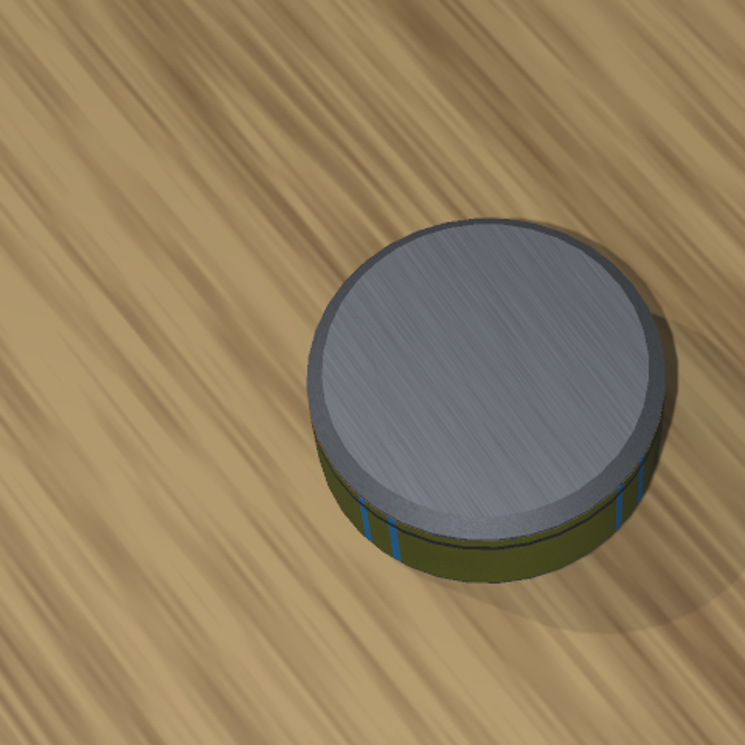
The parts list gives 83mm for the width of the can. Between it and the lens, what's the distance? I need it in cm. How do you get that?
Actual span ≈ 8.3 cm (your figure)
Endpoints: (308, 401), (663, 401)
Apparent span = 663 − 308 = 355 px
Focal length ≈ 2570 px
Distance from the camera = focal length × actual span ÷ apparent span = 2570 × 8.3 ÷ 355 = 60.1 cm
